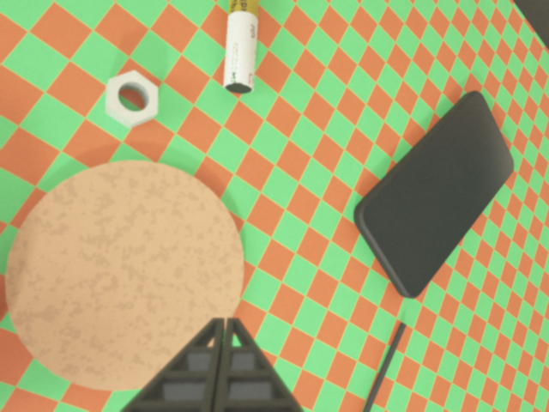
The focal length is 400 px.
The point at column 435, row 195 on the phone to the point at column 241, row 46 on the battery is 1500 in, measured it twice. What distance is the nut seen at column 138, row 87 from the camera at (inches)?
6.6 in
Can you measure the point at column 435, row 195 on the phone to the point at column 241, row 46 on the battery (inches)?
I think there's been a mix-up: it looks like 6 in, not 1500 in.
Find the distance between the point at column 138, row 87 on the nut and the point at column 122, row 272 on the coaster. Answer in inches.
3.1 in
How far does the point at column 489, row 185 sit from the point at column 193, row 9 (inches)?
8.9 in
